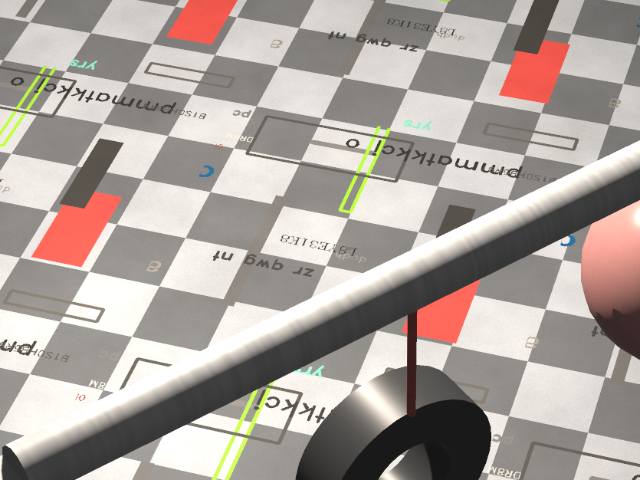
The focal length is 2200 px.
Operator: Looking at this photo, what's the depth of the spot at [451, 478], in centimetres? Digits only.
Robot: 72.9
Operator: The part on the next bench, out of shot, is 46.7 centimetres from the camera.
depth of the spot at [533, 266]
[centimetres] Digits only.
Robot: 100.2
